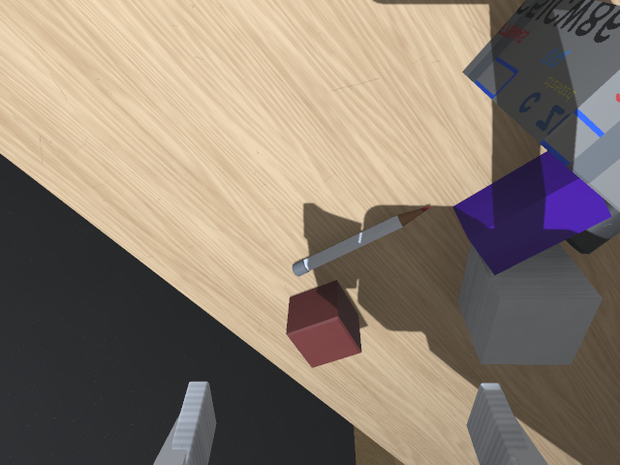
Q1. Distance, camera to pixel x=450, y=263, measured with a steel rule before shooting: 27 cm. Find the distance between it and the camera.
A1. The camera is 27 cm from pixel x=450, y=263.

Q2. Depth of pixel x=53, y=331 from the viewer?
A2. It's 48 cm away.

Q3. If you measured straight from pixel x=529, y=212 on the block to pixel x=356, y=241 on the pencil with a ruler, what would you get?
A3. I get 9 cm.

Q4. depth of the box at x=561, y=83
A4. It's 14 cm away.

